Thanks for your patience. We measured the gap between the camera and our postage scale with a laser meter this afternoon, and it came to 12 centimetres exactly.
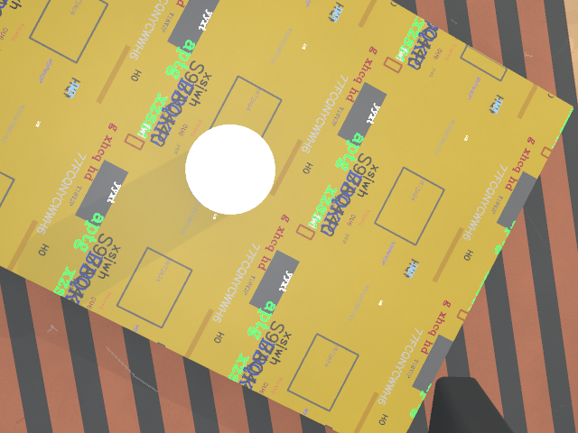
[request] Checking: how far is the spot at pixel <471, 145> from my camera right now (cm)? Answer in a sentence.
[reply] The spot at pixel <471, 145> sits 25 centimetres from the camera.
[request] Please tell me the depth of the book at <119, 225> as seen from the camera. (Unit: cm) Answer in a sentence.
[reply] The book at <119, 225> has a depth from the camera of 23 centimetres.
